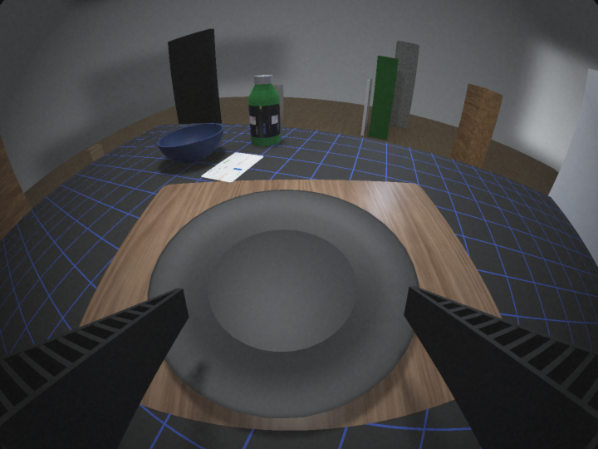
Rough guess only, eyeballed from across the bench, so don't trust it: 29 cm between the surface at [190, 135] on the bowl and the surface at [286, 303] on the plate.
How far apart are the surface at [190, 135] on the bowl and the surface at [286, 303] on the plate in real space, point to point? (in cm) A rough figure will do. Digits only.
36
